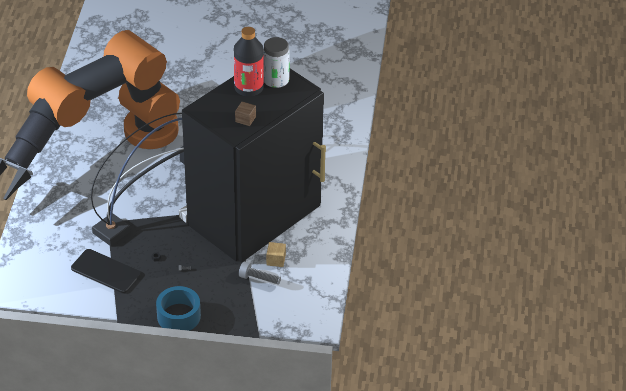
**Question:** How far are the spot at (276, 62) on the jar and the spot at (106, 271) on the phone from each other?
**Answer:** about 0.64 m

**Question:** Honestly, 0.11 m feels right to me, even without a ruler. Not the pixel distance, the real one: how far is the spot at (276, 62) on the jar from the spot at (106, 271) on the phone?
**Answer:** about 0.64 m

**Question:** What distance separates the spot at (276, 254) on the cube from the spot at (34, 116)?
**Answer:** about 0.66 m

